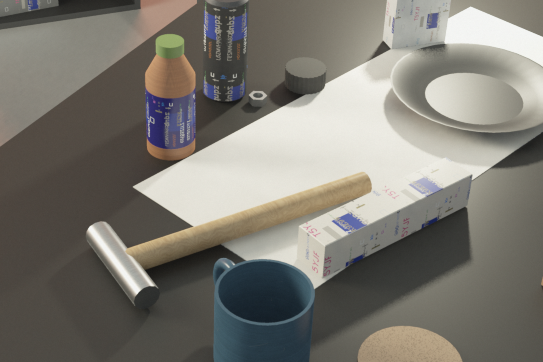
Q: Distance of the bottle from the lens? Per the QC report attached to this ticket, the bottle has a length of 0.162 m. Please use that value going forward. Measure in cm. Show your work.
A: Physical size ≈ 16.2 cm (your figure)
Endpoints: (169, 34), (172, 159)
Size in pixels = √((172 − 169)² + (159 − 34)²) = 125 px
Focal length ≈ 1150 px
Distance from the camera = focal length × physical size ÷ size in pixels = 1150 × 16.2 ÷ 125 = 149.0 cm
